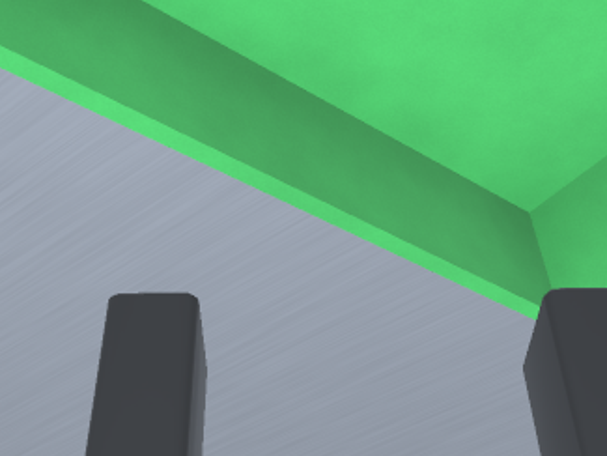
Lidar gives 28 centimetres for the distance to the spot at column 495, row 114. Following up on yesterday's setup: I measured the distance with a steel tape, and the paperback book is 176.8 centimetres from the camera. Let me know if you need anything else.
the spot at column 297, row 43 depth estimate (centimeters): 25.5
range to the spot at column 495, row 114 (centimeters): 28
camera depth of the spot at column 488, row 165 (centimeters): 29.6
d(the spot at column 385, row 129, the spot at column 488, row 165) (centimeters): 3.7
